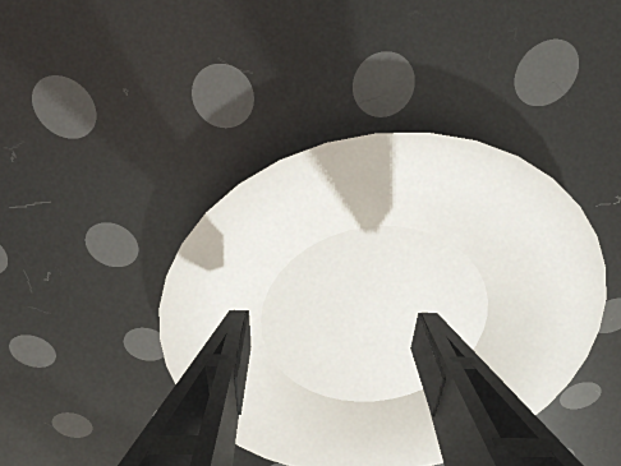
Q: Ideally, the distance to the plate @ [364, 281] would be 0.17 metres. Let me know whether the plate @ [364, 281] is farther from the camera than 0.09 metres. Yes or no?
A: Yes.
